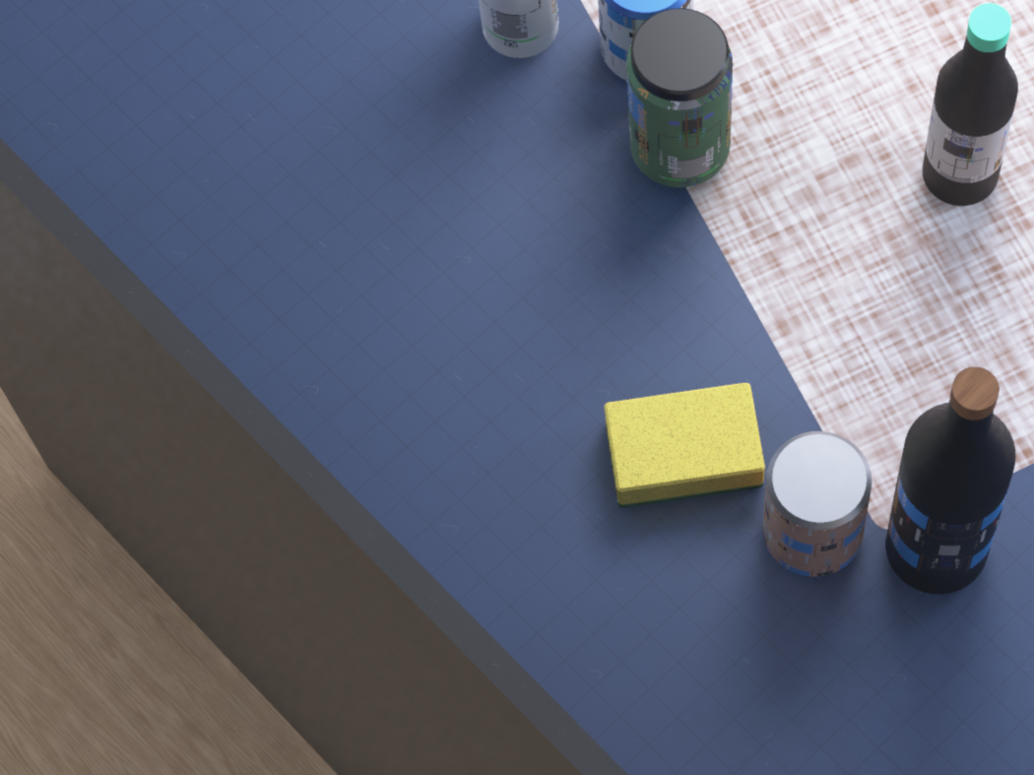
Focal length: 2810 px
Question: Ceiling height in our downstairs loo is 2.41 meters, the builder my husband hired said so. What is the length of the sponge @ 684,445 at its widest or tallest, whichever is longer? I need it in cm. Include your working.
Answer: Distance ≈ 205.8 cm
Opposite edges: (611, 455), (758, 434)
Size in pixels = √((758 - 611)² + (455 - 434)²) = 148 px
Actual size = distance · size in pixels / focal length = 205.8 · 148 / 2810 = 10.8 cm
